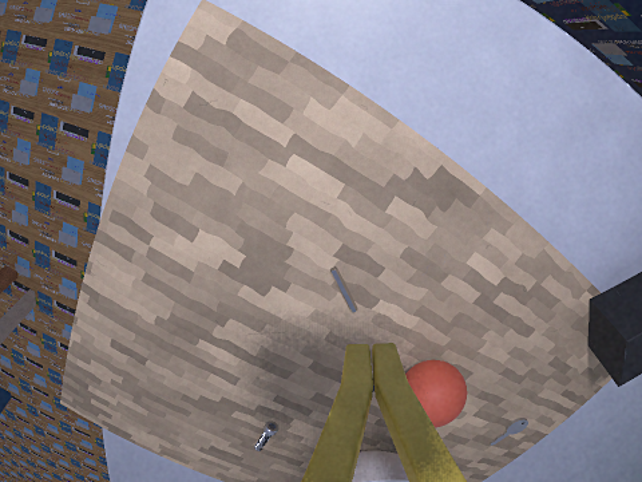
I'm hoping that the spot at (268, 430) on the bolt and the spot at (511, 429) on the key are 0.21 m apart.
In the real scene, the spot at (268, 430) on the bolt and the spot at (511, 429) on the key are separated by 0.239 m, point to point.
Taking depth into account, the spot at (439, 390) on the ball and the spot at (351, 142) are 0.168 m apart.
